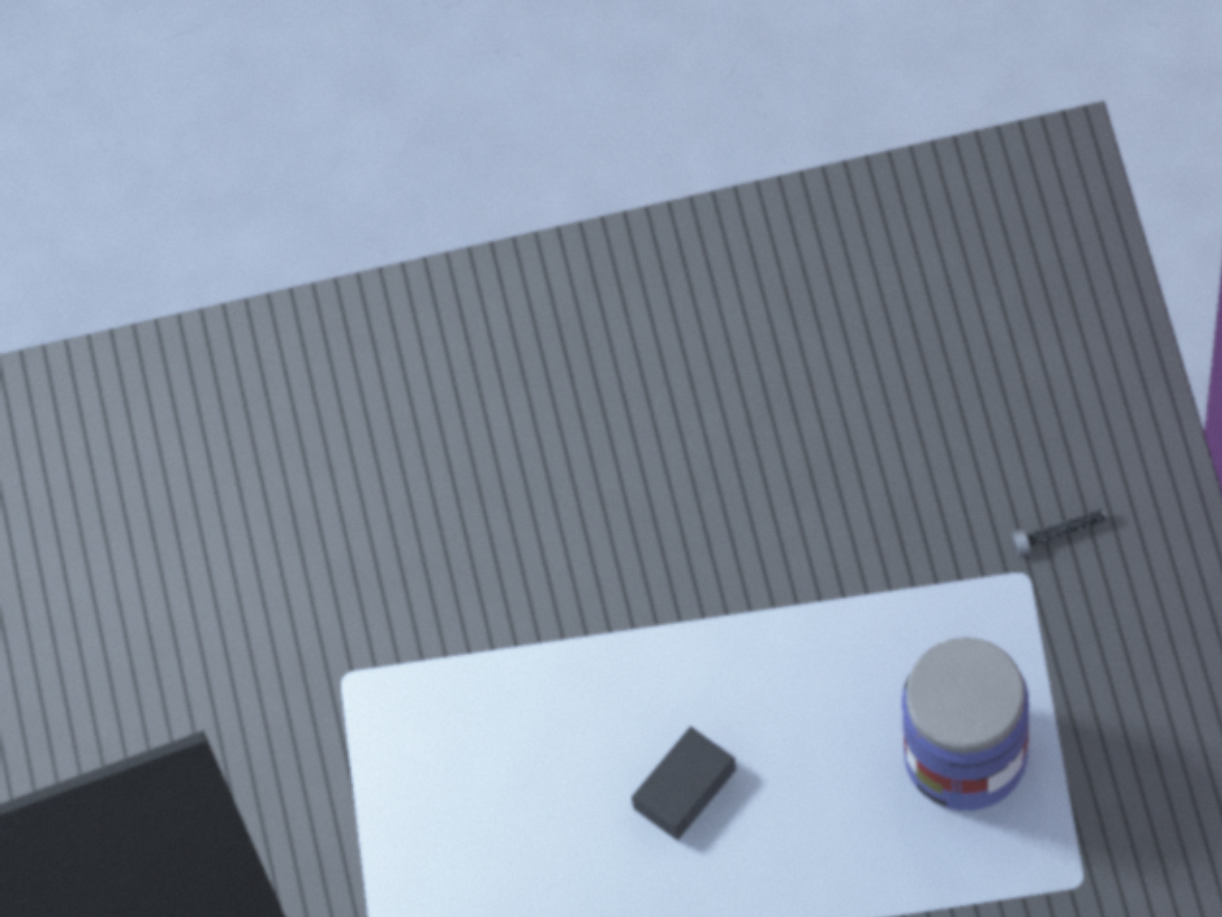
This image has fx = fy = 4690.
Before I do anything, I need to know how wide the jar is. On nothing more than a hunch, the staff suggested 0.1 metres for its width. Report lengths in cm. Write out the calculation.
Distance: about 310.9 cm
Edges: (904, 723), (1027, 723)
Size in the image = 1027 - 904 = 123 px
Actual size = distance * size in the image / focal length = 310.9 * 123 / 4690 = 8.2 cm
